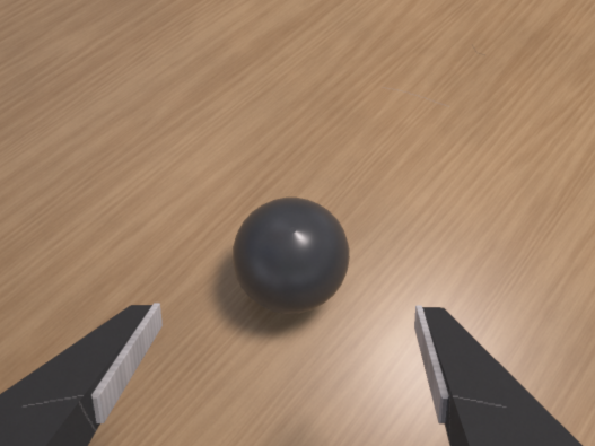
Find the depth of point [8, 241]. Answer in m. about 0.209 meters
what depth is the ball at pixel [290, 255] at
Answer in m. about 0.167 meters
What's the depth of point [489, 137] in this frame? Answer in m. about 0.237 meters
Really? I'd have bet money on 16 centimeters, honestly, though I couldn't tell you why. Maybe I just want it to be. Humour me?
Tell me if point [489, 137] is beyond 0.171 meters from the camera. yes
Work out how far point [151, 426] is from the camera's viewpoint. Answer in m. about 0.181 meters
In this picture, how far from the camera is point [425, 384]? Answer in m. about 0.188 meters
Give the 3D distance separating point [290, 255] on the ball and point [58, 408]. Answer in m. about 0.09 meters
